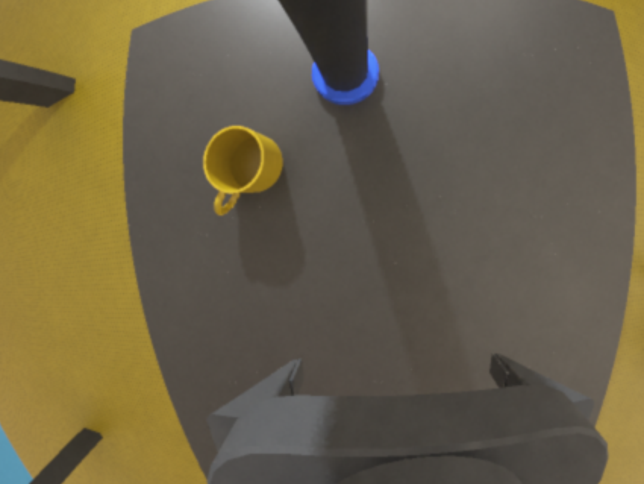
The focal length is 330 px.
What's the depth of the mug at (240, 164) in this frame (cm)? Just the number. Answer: 45.9
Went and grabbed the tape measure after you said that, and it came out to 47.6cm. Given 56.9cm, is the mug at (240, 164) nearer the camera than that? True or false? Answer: true
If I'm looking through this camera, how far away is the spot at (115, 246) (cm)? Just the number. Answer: 148.8
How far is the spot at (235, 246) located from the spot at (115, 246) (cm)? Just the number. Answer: 136.6
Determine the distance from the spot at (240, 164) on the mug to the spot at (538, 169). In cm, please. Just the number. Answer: 44.9
